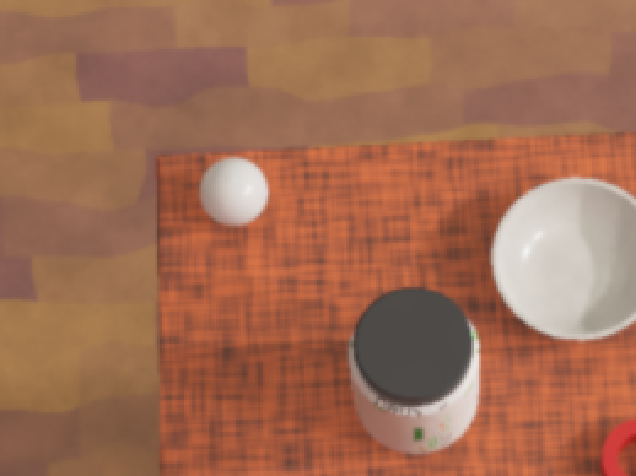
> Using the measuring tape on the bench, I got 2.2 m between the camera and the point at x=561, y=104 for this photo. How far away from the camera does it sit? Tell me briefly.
The stated value is 2.2 m.
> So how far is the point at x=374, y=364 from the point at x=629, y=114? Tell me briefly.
I get 0.98 m.
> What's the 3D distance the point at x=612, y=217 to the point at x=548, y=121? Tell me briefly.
I get 0.83 m.
